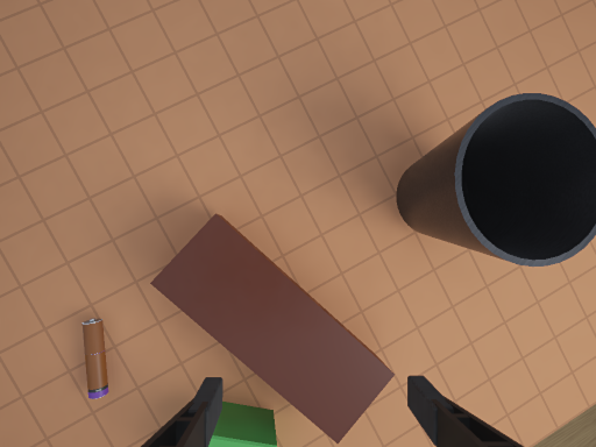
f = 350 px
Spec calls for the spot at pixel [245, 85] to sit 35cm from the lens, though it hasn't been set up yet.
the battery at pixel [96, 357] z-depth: 20cm
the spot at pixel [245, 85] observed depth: 22cm
